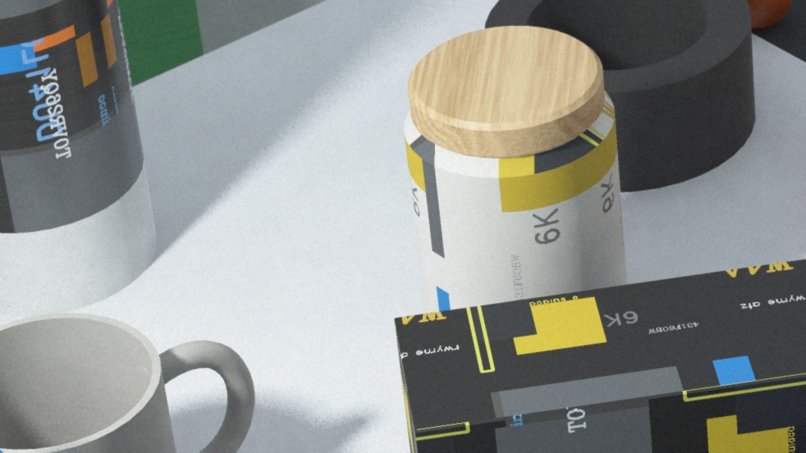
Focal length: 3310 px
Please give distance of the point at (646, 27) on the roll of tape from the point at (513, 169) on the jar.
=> 24.4cm
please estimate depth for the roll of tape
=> 141.6cm
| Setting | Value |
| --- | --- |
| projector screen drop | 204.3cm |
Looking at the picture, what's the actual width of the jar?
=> 7.7cm
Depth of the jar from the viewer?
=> 118.9cm
